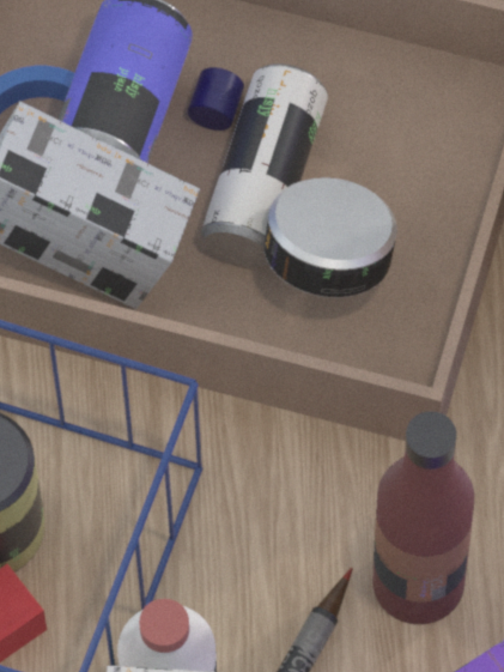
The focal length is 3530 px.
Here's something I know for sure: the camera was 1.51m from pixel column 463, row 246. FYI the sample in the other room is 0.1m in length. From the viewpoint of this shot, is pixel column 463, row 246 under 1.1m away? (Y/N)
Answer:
N
